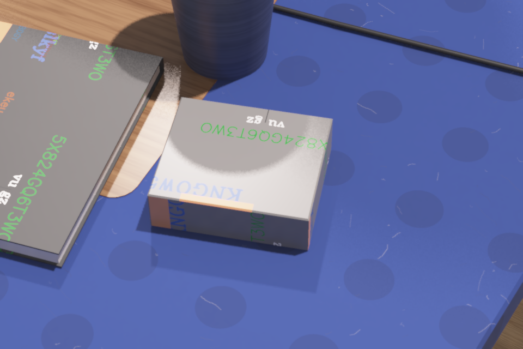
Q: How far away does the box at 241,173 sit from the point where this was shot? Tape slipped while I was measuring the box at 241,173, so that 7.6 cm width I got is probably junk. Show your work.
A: Physical span: about 8.7 cm
Opposite edges: (160, 159), (322, 185)
Apparent span = sqrt((322 - 160)^2 + (185 - 159)^2) = 164 px
Focal length: about 1260 px
Depth = focal length * physical span / apparent span = 1260 * 8.7 / 164 = 66.8 cm
